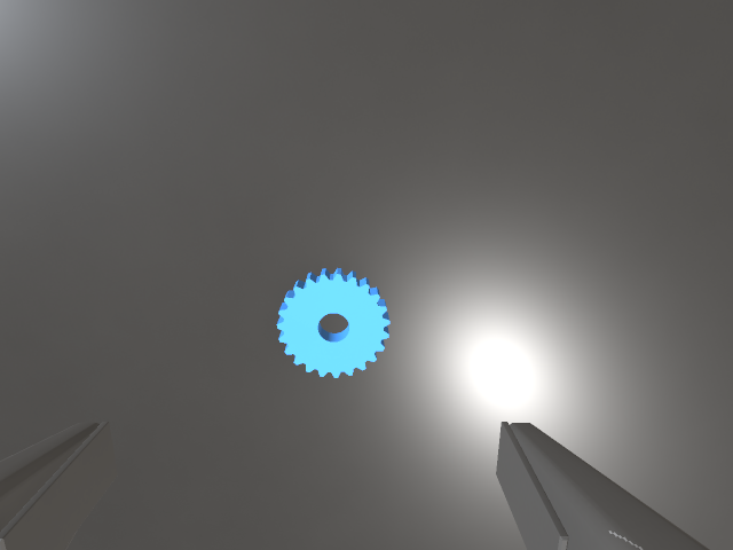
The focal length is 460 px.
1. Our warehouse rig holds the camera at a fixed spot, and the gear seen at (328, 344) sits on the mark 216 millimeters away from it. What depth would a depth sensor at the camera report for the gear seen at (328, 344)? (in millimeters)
216 millimeters.
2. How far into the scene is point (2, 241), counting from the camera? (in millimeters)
About 207 millimeters.
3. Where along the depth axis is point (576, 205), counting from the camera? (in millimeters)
About 210 millimeters.
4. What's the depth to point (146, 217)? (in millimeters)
About 206 millimeters.
